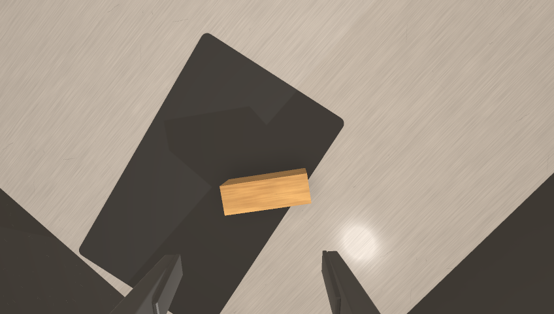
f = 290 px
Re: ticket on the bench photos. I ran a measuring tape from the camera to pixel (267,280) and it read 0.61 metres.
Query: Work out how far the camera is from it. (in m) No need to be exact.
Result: Depth: 0.61 metres.
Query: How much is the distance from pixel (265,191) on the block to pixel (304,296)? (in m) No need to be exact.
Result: I get 0.26 metres.
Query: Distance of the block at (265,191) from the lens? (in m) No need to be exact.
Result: 0.52 metres from the camera.
